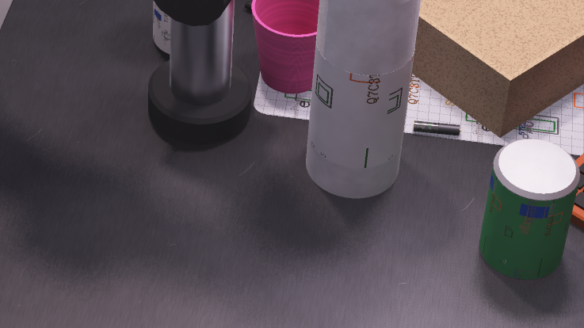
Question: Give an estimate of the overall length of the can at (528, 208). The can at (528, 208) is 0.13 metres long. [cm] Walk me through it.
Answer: Real size = 13.0 cm (your figure)
No estimate is needed, so the answer is 13.0 cm.
